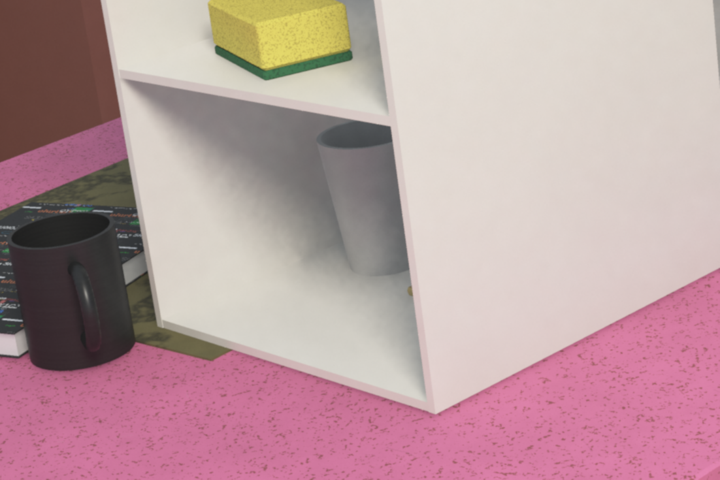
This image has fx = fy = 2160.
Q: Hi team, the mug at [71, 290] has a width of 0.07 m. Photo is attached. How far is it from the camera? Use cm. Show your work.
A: Physical span: about 7.0 cm (from the question)
Endpoints: (19, 301), (125, 280)
Span in pixels = sqrt((125 - 19)^2 + (301 - 280)^2) = 108 px
Distance from the camera = focal length * physical span / span in pixels = 2160 * 7.0 / 108 = 140.0 cm
